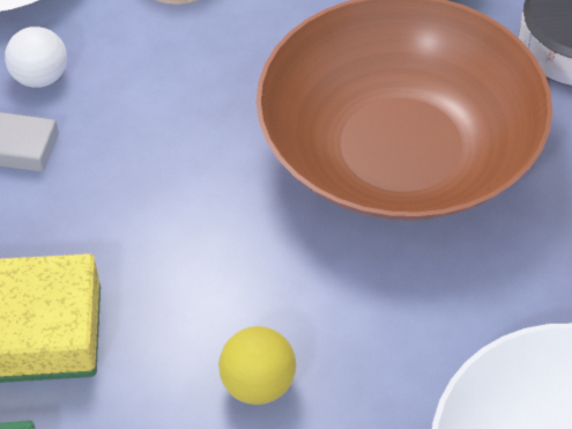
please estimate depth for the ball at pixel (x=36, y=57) 88.3 cm.
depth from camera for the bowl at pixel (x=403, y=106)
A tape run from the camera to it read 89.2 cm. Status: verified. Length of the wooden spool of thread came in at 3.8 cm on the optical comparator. 89.2 cm.
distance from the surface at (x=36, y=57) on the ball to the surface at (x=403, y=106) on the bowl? 24.1 cm.
